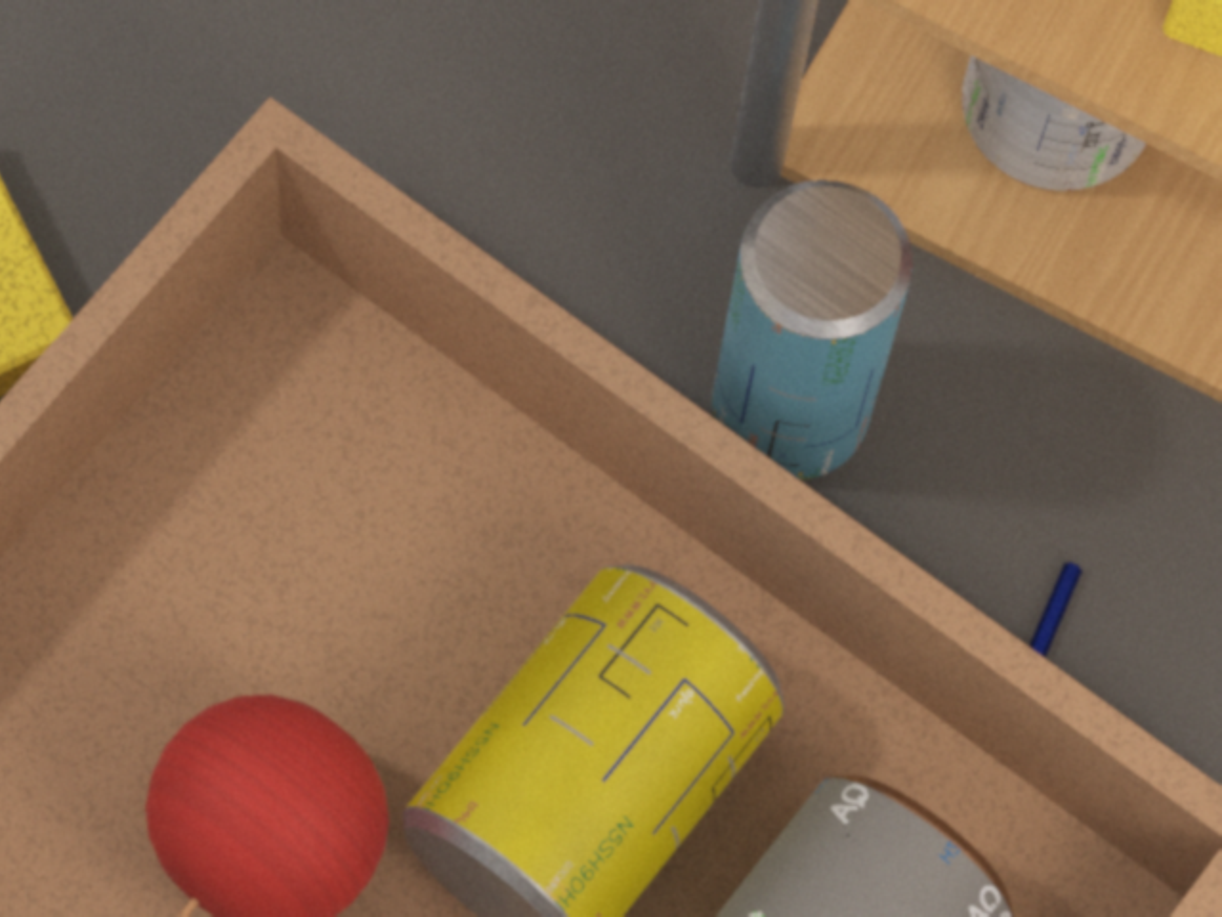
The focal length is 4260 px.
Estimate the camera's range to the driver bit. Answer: About 140 cm from the camera.
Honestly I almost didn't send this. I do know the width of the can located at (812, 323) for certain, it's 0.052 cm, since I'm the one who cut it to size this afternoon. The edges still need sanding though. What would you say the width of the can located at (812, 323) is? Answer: I think there's been a mix-up: it looks like 5 cm, not 0.052 cm.
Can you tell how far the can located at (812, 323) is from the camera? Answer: It's about 130 cm away.
